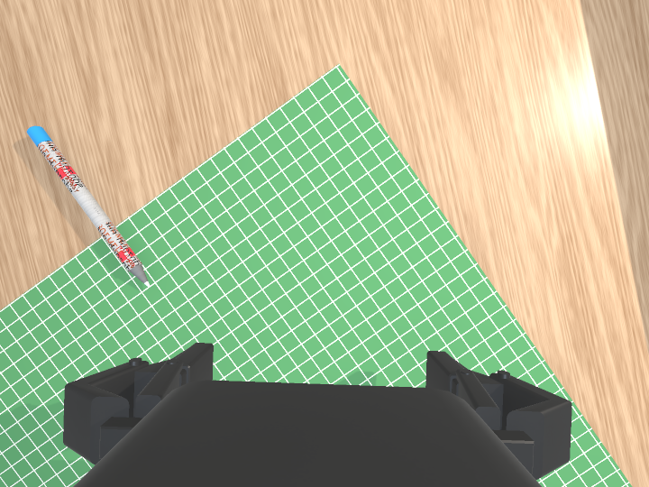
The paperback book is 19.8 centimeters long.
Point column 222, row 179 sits 17.6 centimeters from the camera.
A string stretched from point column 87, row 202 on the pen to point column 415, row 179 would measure 18 centimeters.
